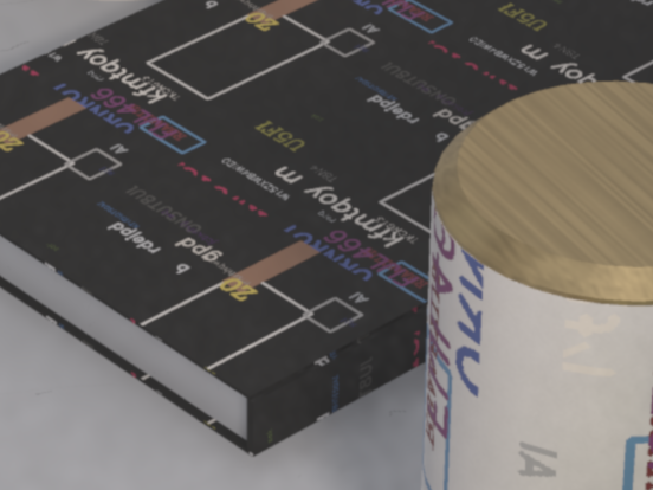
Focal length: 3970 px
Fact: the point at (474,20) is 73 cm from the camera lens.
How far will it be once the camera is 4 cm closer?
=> That comes to 69 cm.
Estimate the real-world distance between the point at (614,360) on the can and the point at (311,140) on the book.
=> 18.2 cm
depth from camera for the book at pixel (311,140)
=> The depth is 69.6 cm.
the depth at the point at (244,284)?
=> Depth: 65.9 cm.
